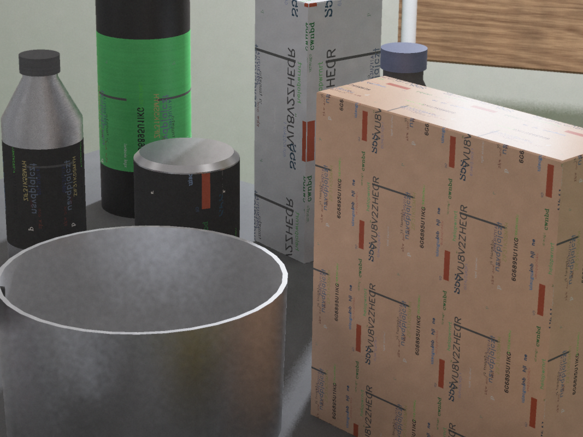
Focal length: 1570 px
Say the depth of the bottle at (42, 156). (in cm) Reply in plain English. The depth is 115 centimetres.
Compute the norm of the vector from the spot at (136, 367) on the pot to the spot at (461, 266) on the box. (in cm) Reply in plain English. Straight line: 18 centimetres.
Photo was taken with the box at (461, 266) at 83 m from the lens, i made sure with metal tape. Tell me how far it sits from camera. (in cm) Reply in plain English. 83 m can't be right. It looks like about 83 centimetres.
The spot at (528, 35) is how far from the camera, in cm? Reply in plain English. It's about 281 centimetres away.
